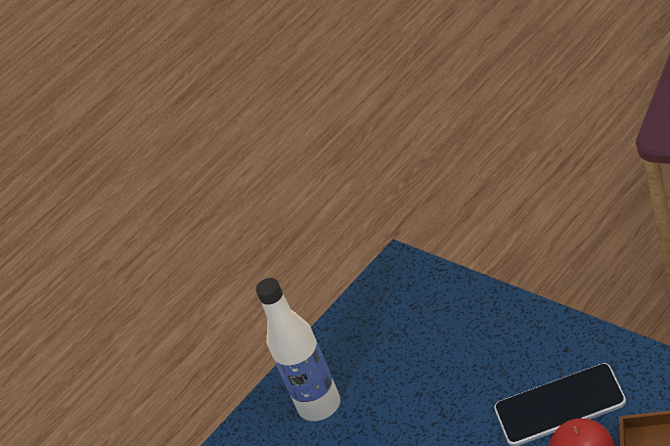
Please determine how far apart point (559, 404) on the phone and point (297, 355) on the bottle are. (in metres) 0.34 m or so.
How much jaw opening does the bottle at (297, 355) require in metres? Looks like 0.06 m.
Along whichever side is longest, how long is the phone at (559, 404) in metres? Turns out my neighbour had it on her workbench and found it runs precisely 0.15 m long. 0.15 m end to end.
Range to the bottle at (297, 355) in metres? That's 1.97 m.
